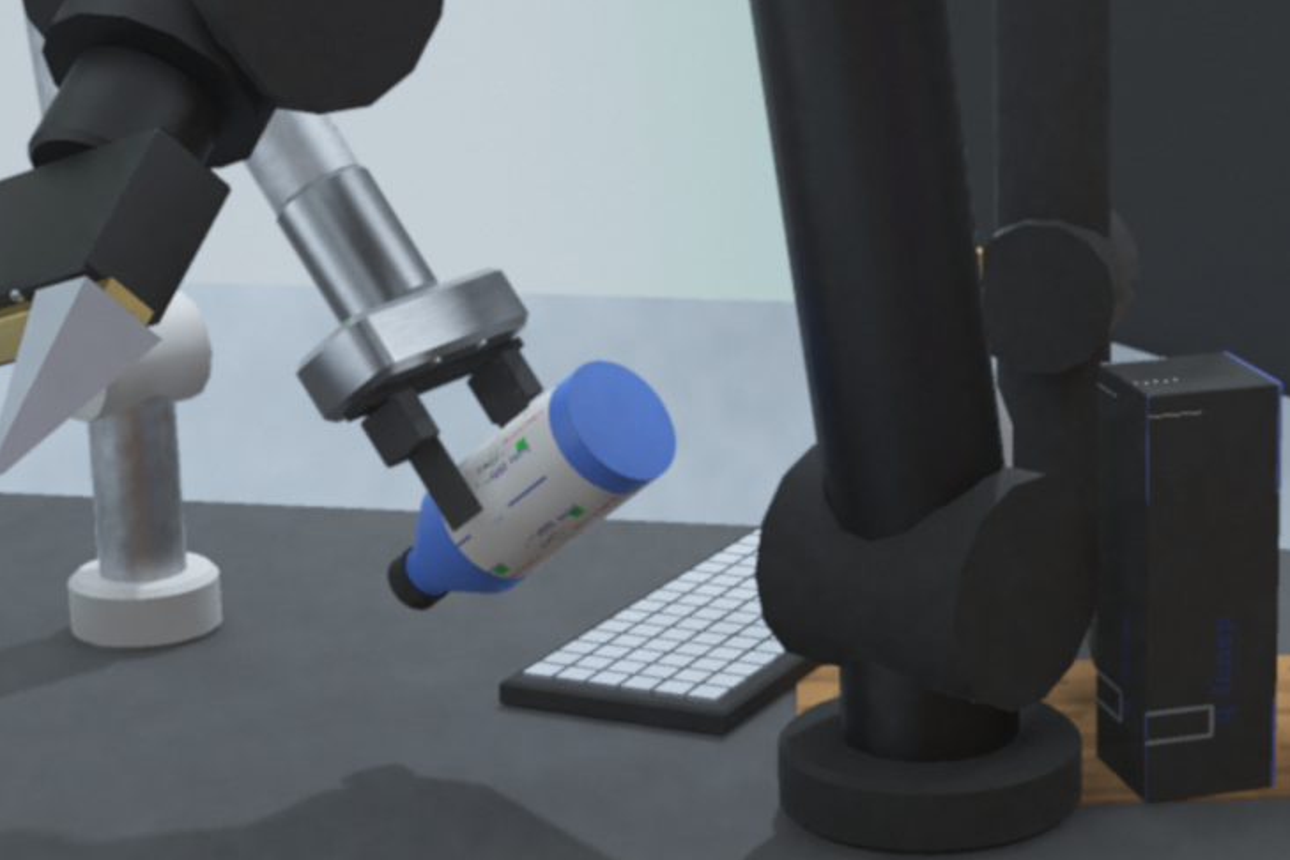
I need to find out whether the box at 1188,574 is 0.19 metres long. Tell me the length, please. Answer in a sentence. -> It comes to about 0.21 metres.
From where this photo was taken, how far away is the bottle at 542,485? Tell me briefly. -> Maybe 1.54 metres.
